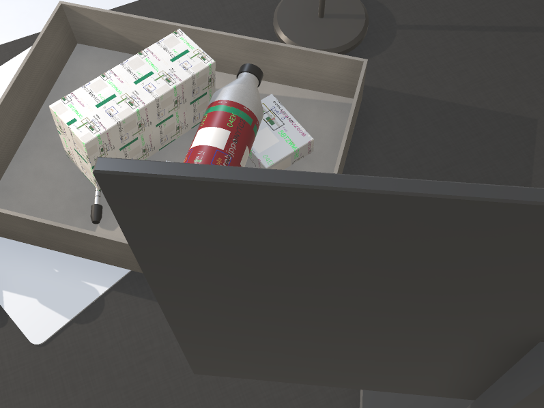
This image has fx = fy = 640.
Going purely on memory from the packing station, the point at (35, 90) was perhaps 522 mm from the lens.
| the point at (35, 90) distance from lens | 809 mm |
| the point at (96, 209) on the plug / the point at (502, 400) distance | 483 mm |
